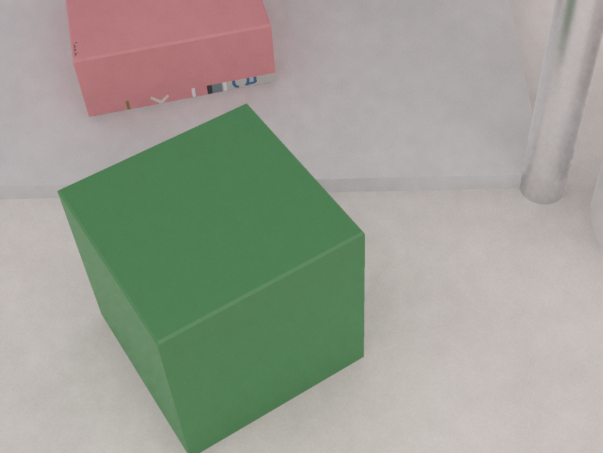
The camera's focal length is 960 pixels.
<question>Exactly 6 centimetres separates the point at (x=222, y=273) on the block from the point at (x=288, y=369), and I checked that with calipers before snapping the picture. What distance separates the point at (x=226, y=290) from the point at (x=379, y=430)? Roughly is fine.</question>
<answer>about 10 centimetres</answer>
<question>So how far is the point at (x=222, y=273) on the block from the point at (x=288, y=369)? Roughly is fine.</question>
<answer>6 centimetres</answer>
